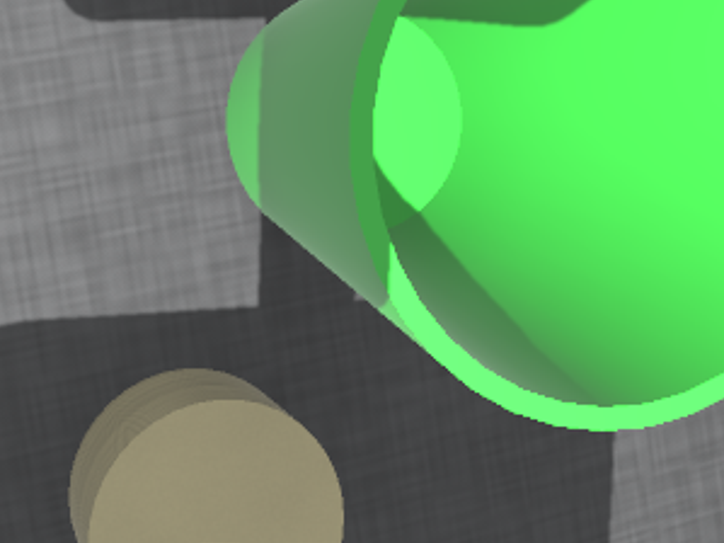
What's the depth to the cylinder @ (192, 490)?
21 cm.
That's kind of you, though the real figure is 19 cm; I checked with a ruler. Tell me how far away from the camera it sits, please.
19 cm.
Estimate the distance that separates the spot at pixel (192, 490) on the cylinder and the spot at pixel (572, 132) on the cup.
8 cm.
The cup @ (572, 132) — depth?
19 cm.
